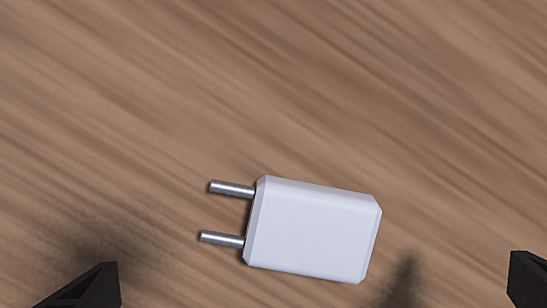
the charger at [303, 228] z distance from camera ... 19.1 centimeters
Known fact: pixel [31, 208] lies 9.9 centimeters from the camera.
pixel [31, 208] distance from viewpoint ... 9.9 centimeters
